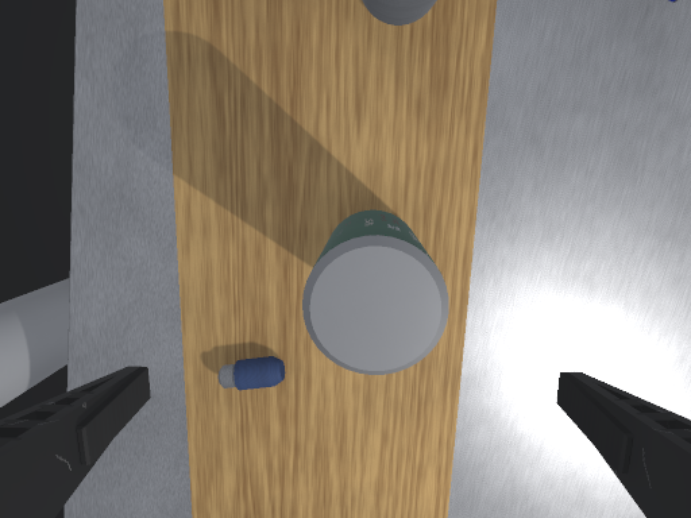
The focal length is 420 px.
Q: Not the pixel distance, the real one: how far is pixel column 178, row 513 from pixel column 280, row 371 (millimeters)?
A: approx. 174 mm
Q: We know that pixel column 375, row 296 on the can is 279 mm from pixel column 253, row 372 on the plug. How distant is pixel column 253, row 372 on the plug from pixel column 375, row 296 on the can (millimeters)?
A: 279 mm
